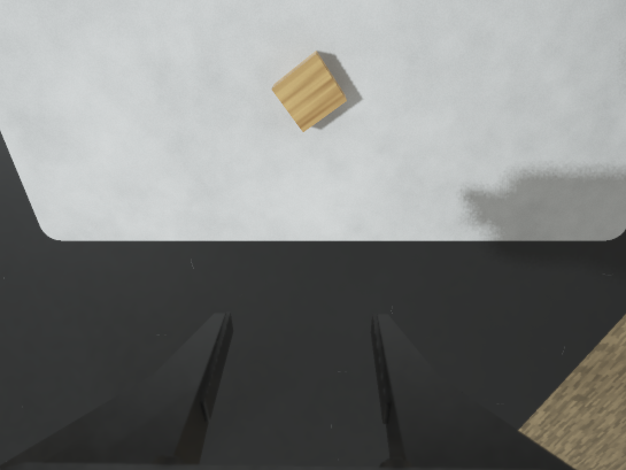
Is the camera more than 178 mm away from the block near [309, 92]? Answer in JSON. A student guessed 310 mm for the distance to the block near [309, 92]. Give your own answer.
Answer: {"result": true}
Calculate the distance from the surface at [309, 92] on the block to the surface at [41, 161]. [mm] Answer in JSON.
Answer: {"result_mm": 186}
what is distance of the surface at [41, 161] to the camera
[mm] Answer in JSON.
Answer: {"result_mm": 273}
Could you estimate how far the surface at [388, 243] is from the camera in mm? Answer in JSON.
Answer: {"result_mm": 304}
